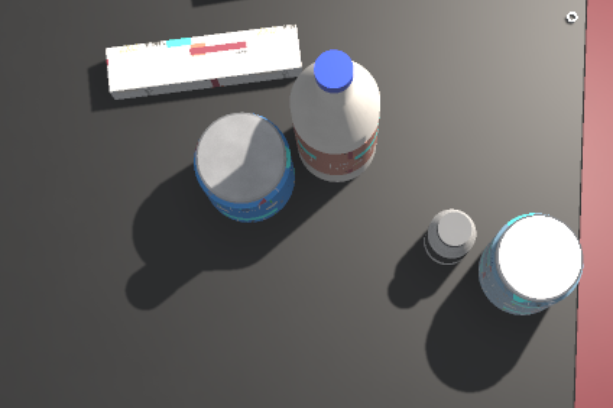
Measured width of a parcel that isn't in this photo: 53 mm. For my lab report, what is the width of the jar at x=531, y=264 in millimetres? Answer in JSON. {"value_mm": 77}
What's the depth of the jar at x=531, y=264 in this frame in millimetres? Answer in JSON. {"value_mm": 1176}
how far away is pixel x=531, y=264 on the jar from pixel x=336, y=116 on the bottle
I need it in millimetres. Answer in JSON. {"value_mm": 216}
